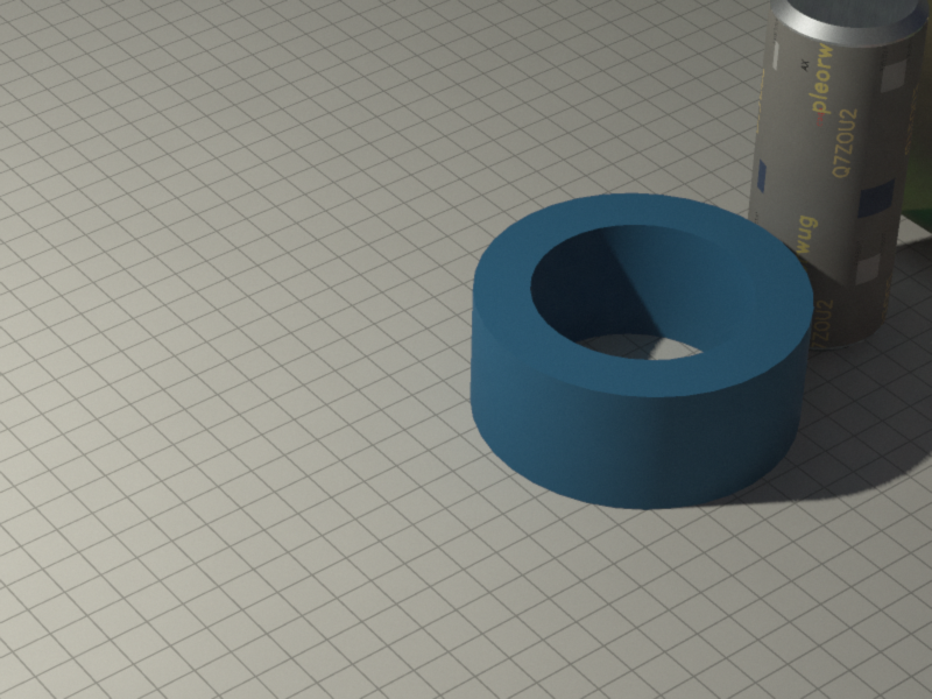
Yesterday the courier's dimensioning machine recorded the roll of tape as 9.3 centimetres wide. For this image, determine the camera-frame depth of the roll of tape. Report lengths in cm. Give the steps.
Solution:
Actual span ≈ 9.3 cm (from the question)
Edge pixels: (472, 340), (807, 361)
Span in the image = √((807 - 472)² + (361 - 340)²) = 336 px
Focal length ≈ 2760 px
Distance from the camera = focal length · actual span / span in the image = 2760 · 9.3 / 336 = 76.4 cm
